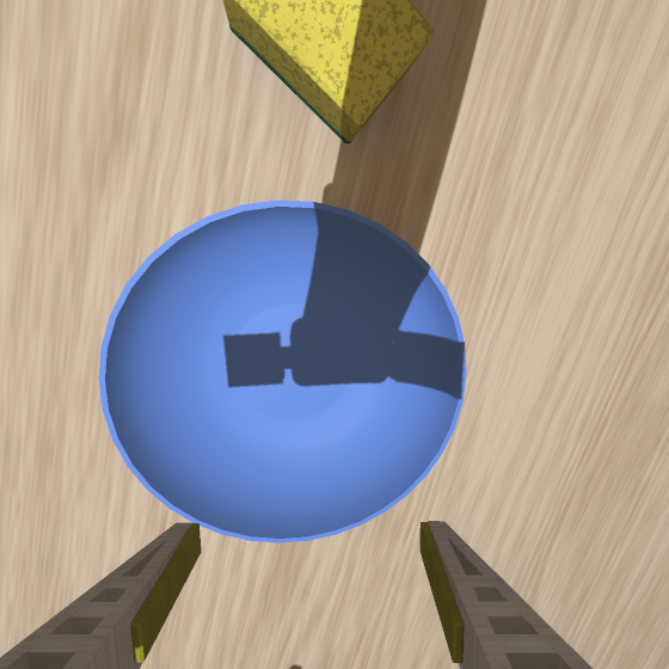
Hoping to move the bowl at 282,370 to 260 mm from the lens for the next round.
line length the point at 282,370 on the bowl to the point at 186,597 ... 200 mm.
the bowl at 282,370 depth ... 248 mm.
